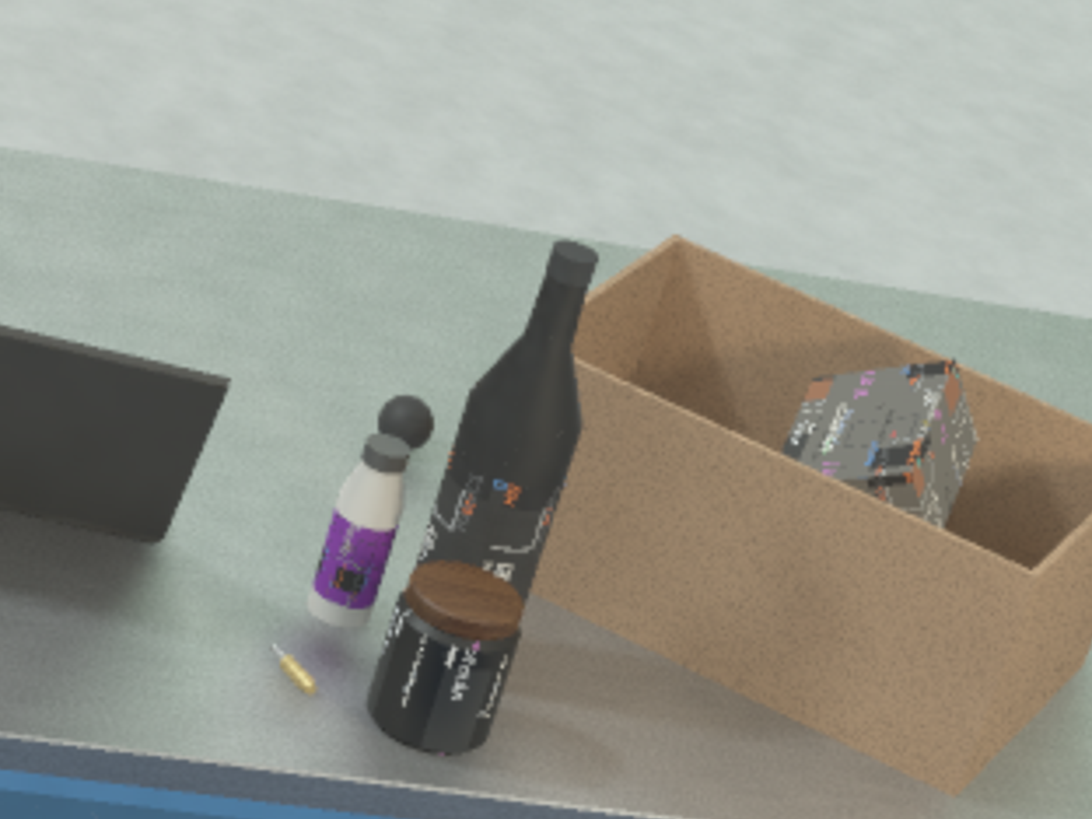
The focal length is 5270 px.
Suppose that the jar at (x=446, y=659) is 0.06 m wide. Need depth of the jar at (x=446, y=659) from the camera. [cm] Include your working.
Actual size = 6.0 cm (from the question)
Edge pixels: (388, 639), (505, 676)
Apparent size = √((505 - 388)² + (676 - 639)²) = 123 px
Distance = focal length · actual size / apparent size = 5270 · 6.0 / 123 = 257.1 cm
